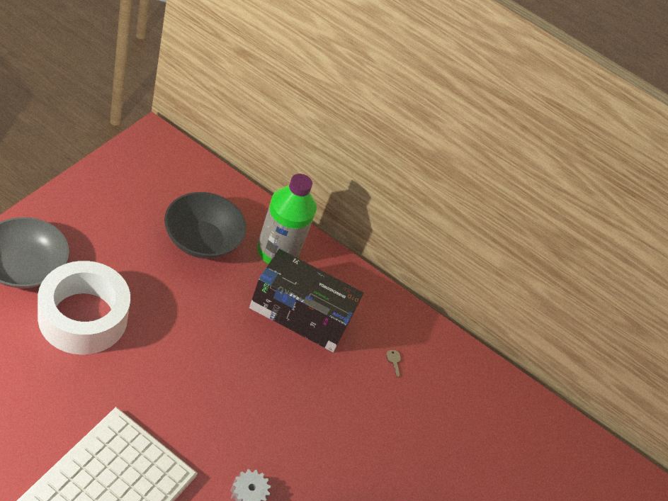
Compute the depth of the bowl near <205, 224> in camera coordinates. Maybe 1265 mm.
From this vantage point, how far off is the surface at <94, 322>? Maybe 1066 mm.
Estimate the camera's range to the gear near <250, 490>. It's about 1016 mm away.
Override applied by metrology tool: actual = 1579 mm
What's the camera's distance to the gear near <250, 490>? The camera is 1579 mm from the gear near <250, 490>.
